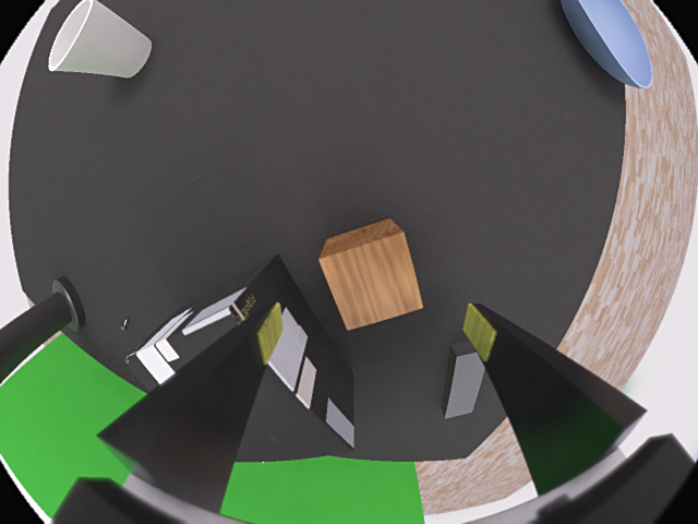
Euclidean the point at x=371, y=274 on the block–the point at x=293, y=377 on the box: 7 centimetres
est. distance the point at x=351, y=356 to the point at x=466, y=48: 29 centimetres
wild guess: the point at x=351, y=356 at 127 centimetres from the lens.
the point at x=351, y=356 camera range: 22 centimetres
